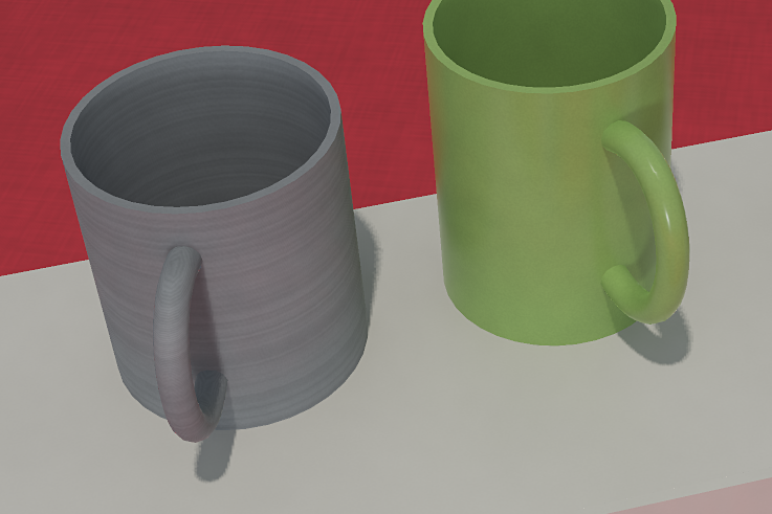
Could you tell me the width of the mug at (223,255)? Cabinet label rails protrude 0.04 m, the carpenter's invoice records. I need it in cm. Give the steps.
Depth ≈ 50.4 cm
Endpoints: (92, 272), (352, 202)
Apparent size = √((352 − 92)² + (272 − 202)²) = 269 px
Focal length ≈ 1670 px
Real size = depth × apparent size / focal length = 50.4 × 269 / 1670 = 8.1 cm
